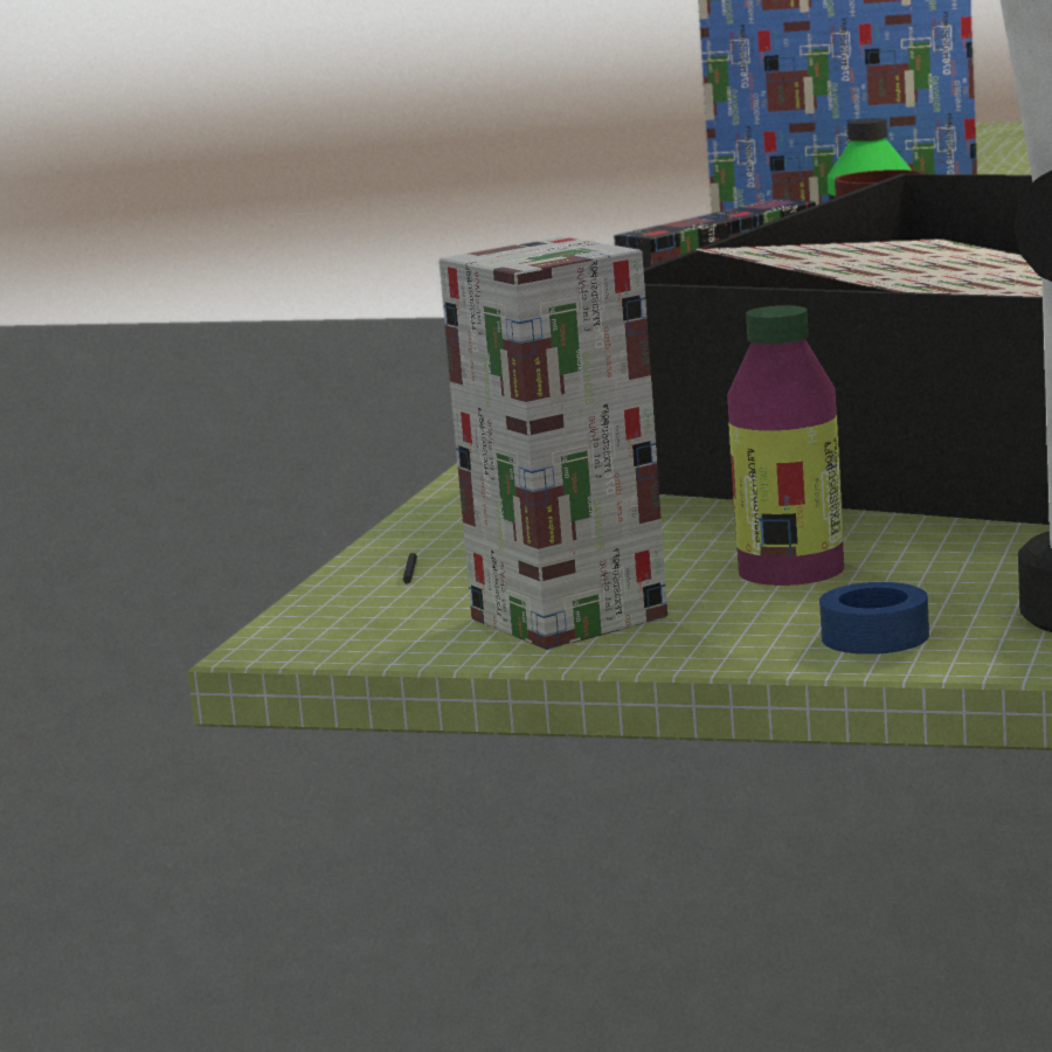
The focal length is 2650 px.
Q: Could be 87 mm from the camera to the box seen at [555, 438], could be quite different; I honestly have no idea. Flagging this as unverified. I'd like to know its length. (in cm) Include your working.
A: Depth ≈ 124.7 cm
Edge pixels: (539, 241), (575, 642)
Span in the image = √((575 − 539)² + (642 − 241)²) = 403 px
Physical span = depth × span in the image ÷ focal length = 124.7 × 403 ÷ 2650 = 19.0 cm
